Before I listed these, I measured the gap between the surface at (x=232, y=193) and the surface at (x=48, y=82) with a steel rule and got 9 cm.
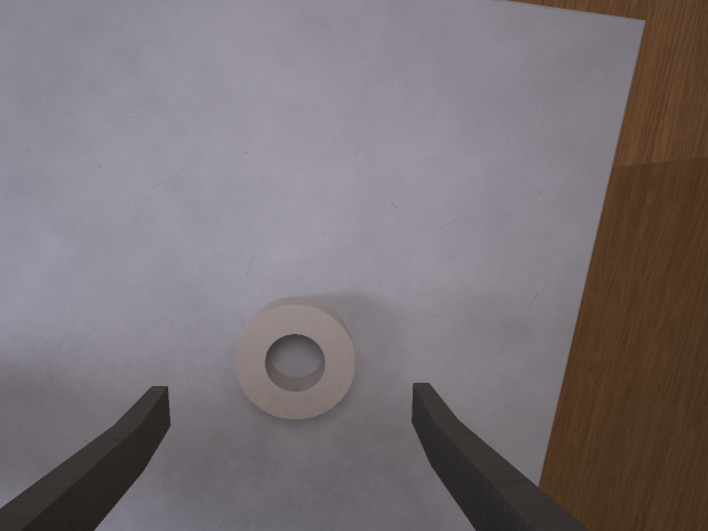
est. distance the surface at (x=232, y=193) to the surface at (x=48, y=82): 9 cm
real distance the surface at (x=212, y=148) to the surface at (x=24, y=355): 13.2 cm
